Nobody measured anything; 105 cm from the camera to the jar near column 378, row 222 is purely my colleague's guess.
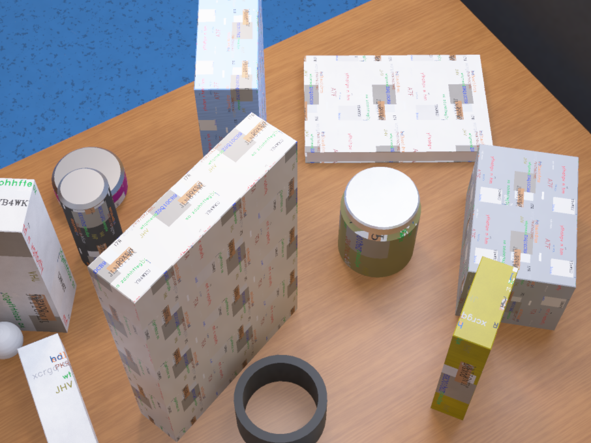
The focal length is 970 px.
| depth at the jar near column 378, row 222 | 101 cm |
